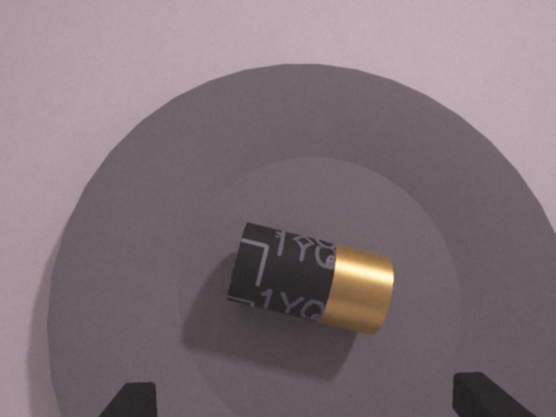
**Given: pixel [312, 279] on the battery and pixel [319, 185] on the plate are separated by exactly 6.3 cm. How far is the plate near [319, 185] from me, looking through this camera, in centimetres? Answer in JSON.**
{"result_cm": 20.4}

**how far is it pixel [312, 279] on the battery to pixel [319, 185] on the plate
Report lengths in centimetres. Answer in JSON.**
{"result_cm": 6.3}

